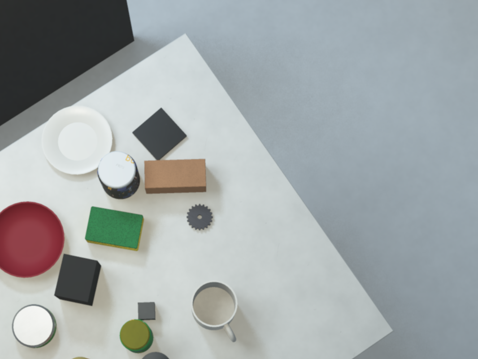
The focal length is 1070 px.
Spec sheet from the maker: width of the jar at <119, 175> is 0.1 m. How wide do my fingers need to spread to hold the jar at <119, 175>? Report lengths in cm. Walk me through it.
Physical size = 10.0 cm (given)
Answer: 10.0 cm
